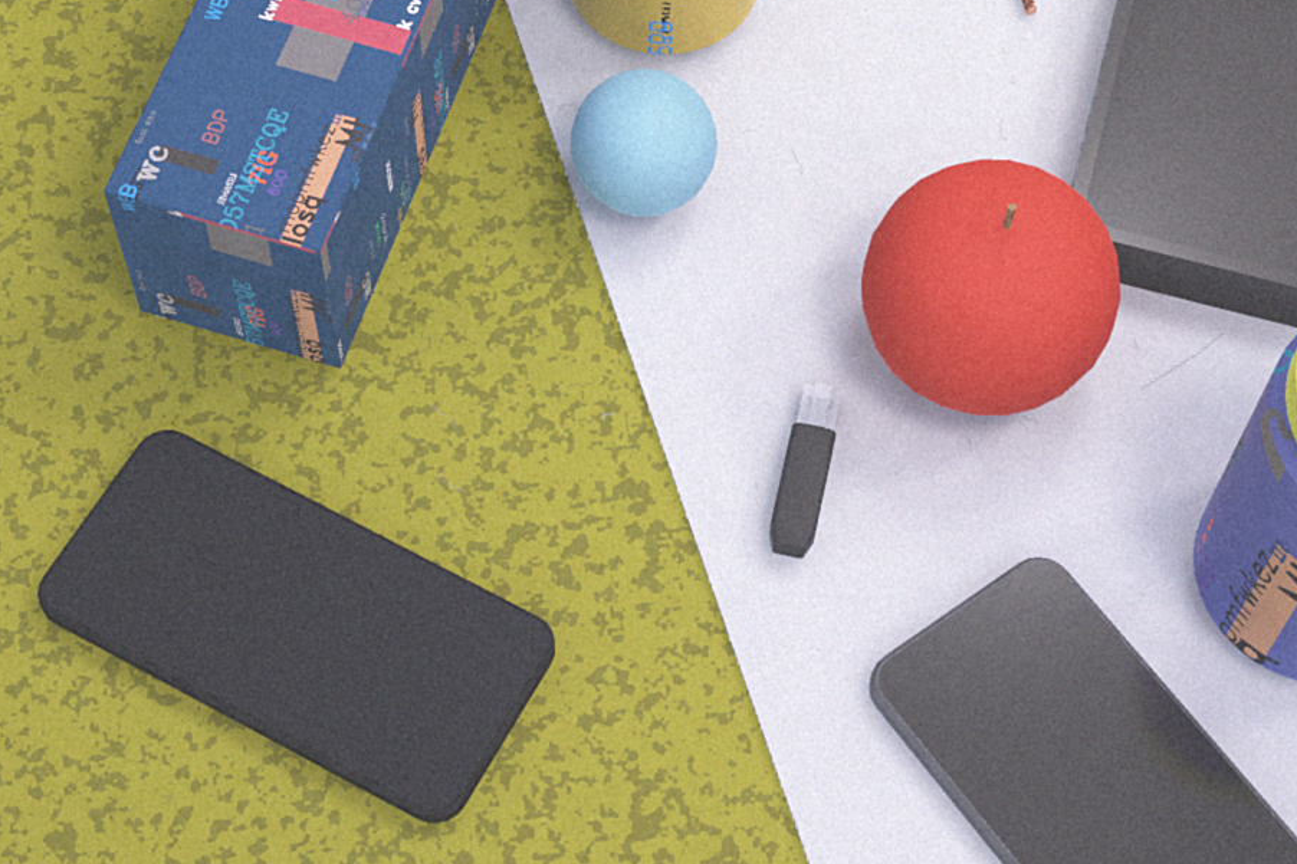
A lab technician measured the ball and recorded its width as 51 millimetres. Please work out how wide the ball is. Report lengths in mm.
51
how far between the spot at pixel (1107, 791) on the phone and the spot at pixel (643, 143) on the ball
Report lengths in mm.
271
